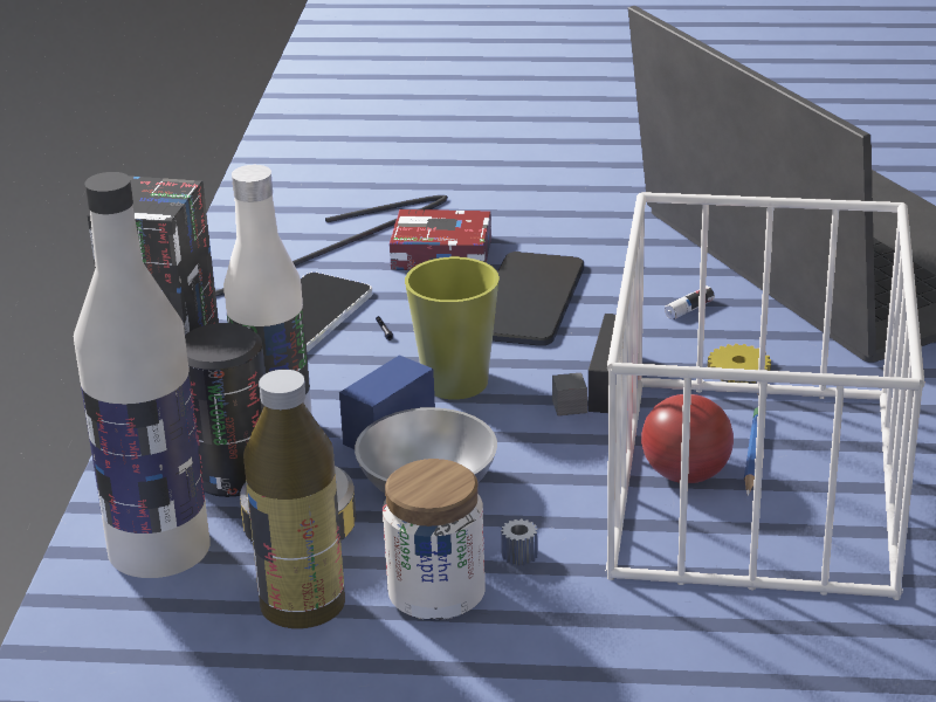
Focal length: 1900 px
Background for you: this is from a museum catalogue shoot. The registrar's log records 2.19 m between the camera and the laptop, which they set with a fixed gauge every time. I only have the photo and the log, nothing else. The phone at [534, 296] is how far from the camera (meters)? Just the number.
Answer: 2.33
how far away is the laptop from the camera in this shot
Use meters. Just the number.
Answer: 2.19
